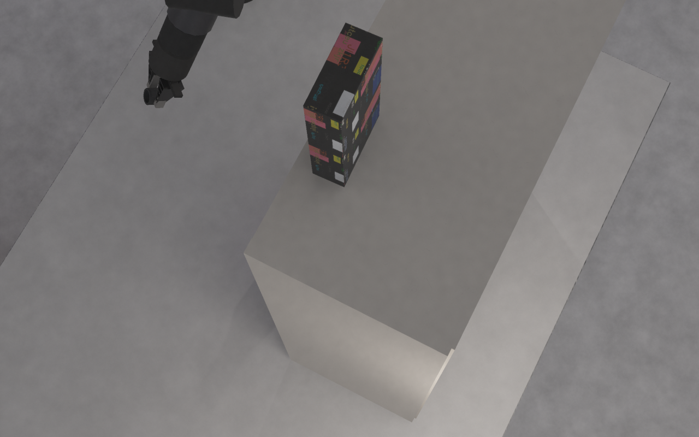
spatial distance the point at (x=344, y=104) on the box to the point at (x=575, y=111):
42.6 inches
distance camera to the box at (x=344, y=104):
35.4 inches
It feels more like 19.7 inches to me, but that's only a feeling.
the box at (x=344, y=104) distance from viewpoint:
35.4 inches
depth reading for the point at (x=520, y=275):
71.2 inches
